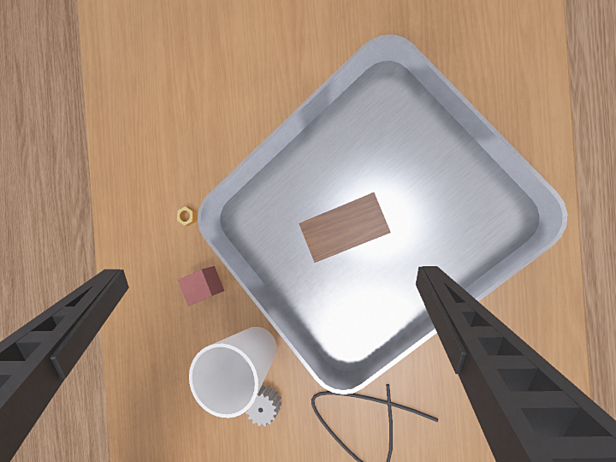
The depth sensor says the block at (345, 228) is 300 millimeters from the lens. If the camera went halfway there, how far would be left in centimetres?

15 cm

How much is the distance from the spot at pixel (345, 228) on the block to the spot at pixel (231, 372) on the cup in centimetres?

~16.9 cm

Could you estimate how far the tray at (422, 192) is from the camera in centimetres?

~31 cm

